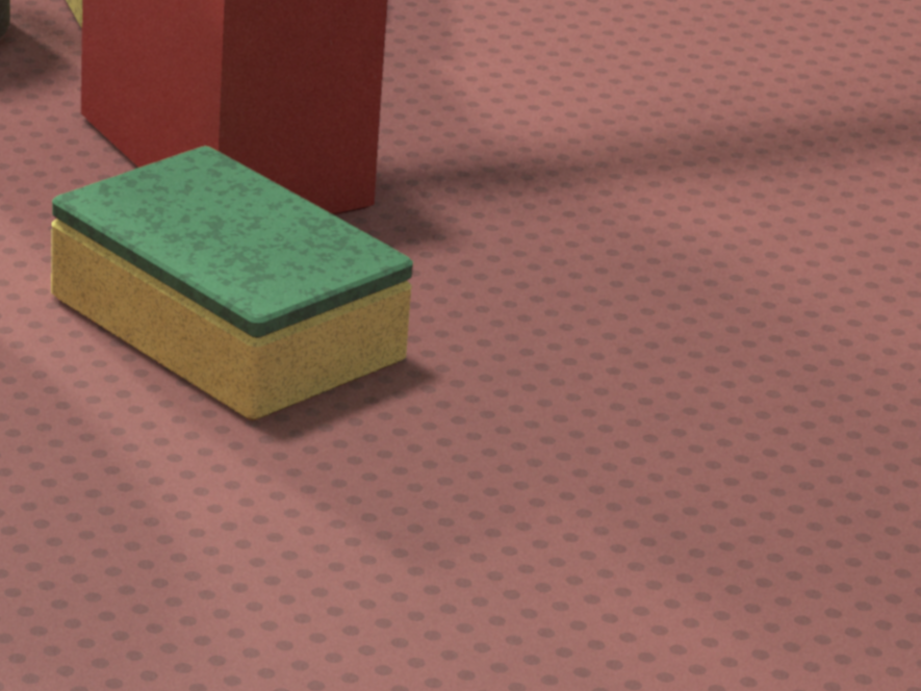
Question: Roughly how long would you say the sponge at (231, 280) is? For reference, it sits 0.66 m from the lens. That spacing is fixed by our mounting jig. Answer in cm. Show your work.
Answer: Depth ≈ 66.0 cm (as stated)
Opposite edges: (66, 192), (383, 368)
Apparent size = √((383 − 66)² + (368 − 192)²) = 363 px
Focal length ≈ 3210 px
True size = depth × apparent size ÷ focal length = 66.0 × 363 ÷ 3210 = 7.5 cm
